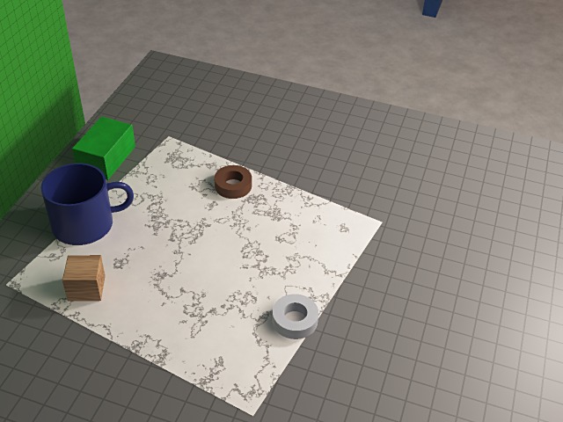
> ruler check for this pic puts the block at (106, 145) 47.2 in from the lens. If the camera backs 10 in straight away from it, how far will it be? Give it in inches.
57.2 in.
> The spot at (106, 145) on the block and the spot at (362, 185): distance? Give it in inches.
16.6 in.
